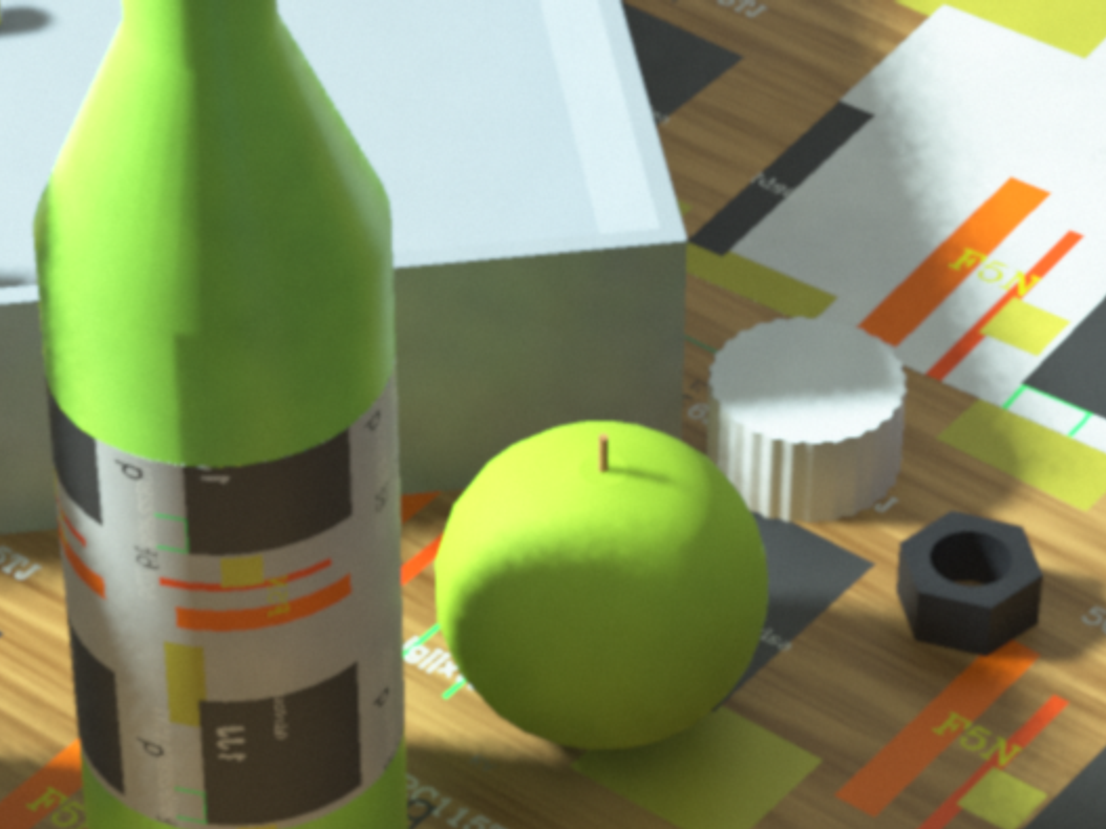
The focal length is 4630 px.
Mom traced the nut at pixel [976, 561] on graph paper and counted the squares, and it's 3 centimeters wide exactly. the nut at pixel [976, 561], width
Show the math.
Actual size = 3.0 cm (from the question)
No estimate is needed, so the answer is 3.0 cm.
